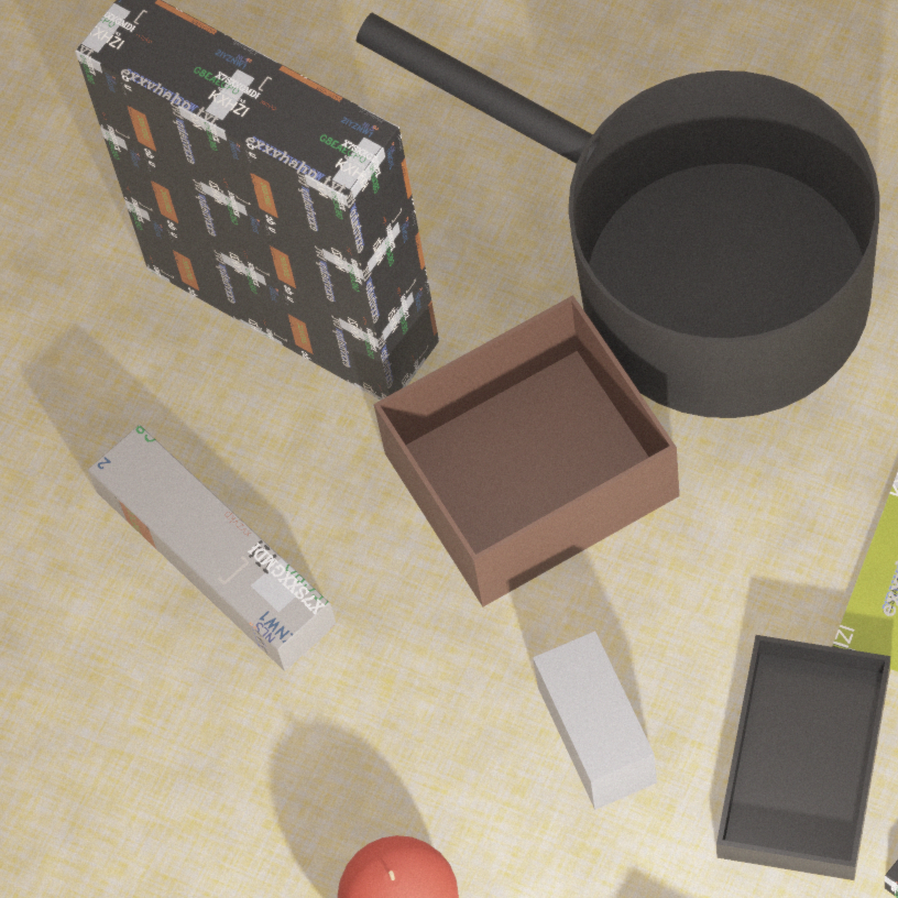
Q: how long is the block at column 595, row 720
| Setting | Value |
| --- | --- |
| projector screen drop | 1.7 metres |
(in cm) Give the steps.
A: Depth ≈ 225.3 cm
Edges: (561, 646), (630, 794)
Span in the image = √((630 − 561)² + (794 − 646)²) = 163 px
Focal length ≈ 3620 px
Real span = depth × span in the image ÷ focal length = 225.3 × 163 ÷ 3620 = 10.1 cm
